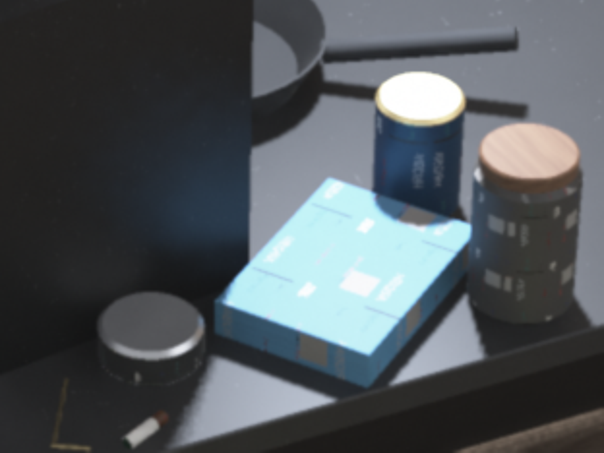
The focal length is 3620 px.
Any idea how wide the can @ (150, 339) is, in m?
0.08
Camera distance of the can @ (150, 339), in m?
2.87
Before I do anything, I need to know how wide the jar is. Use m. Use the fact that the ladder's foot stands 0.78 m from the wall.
0.09
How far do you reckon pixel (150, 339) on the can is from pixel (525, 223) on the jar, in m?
0.31
